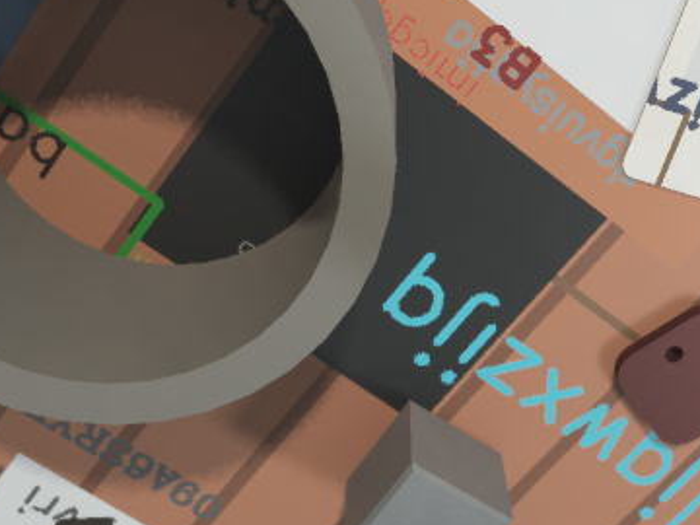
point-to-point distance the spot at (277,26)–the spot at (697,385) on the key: 11.7 cm
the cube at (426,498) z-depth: 18.9 cm
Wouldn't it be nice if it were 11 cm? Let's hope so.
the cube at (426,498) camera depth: 18.9 cm
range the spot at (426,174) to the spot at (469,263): 2.2 cm
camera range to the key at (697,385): 20.1 cm
